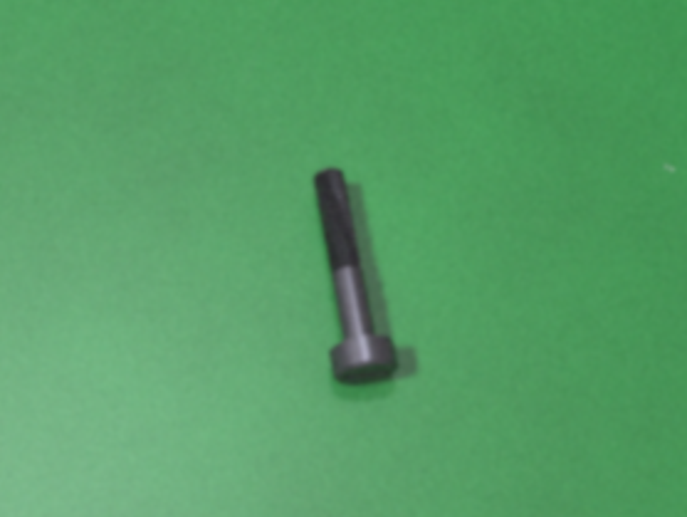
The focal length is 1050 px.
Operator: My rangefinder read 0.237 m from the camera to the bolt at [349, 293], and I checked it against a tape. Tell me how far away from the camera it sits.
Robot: 0.237 m
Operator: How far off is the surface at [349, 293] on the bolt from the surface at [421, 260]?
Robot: 0.027 m
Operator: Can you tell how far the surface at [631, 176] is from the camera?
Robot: 0.277 m
